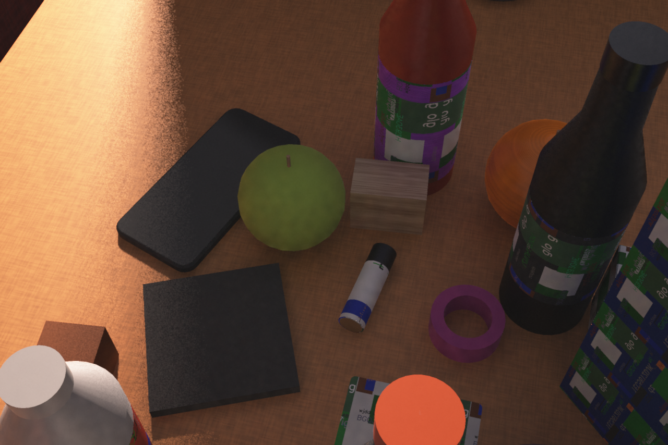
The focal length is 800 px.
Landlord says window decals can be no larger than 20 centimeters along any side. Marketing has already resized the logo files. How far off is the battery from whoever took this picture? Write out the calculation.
True size: about 6.7 cm
Endpoints: (348, 330), (388, 245)
Size in pixels = sqrt((388 - 348)^2 + (330 - 245)^2) = 94 px
Depth = focal length * true size / size in pixels = 800 * 6.7 / 94 = 57.0 cm
